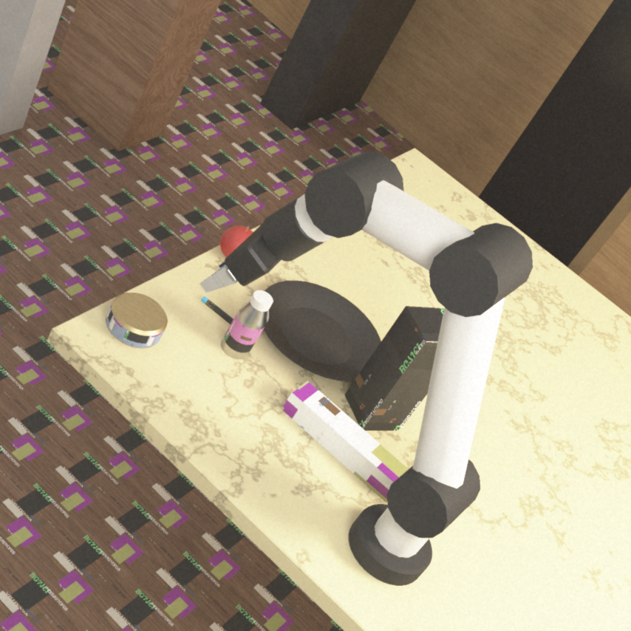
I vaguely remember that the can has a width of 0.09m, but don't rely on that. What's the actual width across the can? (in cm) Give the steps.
Depth ≈ 162.5 cm
Endpoints: (110, 307), (162, 333)
Apparent size = √((162 - 110)² + (333 - 307)²) = 58 px
Focal length ≈ 1150 px
True size = depth · apparent size / focal length = 162.5 · 58 / 1150 = 8.2 cm
